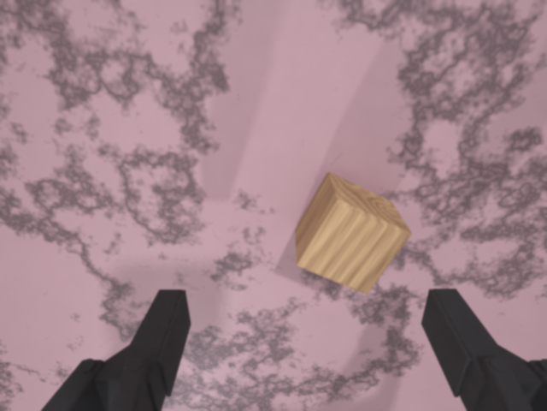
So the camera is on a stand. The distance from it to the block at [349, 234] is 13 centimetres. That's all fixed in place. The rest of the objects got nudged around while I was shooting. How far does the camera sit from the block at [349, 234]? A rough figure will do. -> 13 centimetres.
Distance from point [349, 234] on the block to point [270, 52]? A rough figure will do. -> 7 centimetres.
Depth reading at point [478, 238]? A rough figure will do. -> 16 centimetres.
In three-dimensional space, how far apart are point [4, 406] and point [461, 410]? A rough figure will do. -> 28 centimetres.
